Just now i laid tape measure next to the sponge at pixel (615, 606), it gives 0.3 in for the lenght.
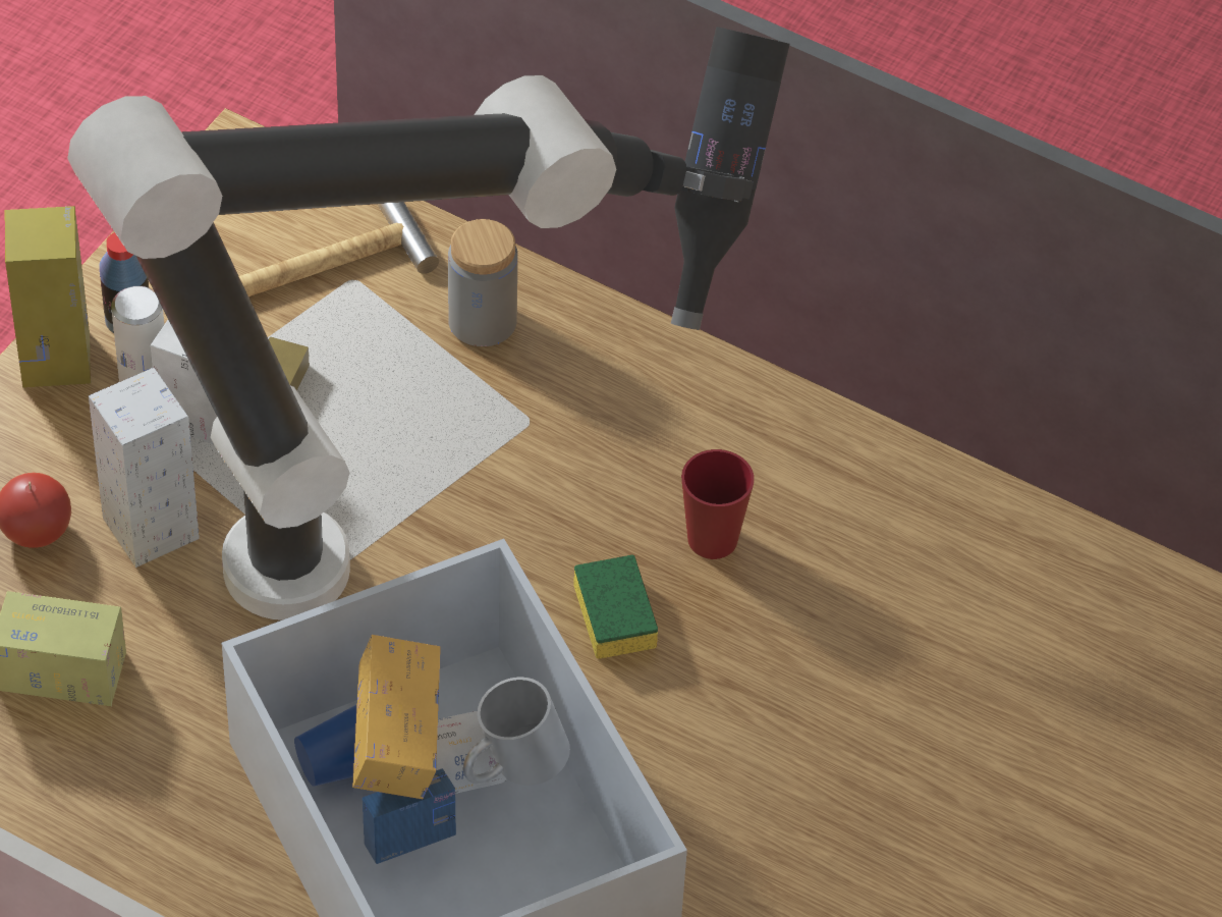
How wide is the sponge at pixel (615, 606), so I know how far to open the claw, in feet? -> 0.2ft
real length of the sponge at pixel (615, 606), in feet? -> 0.3 in can't be right. It looks like about 0.3ft.
